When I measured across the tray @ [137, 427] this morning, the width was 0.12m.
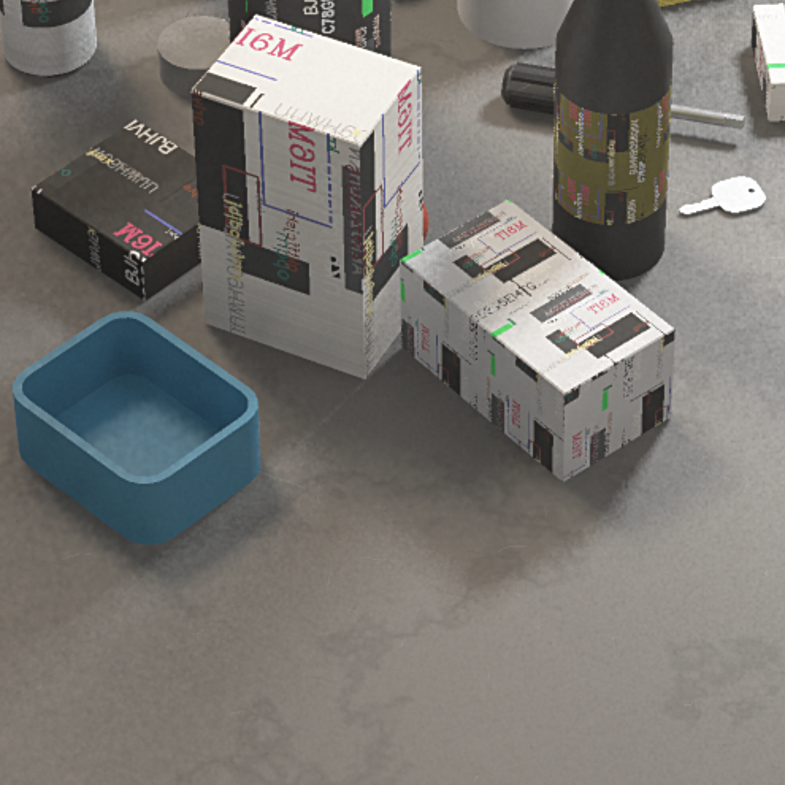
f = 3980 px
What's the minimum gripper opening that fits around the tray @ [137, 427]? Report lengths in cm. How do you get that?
Physical size: about 12.0 cm (your figure)
So the width is 12.0 cm.
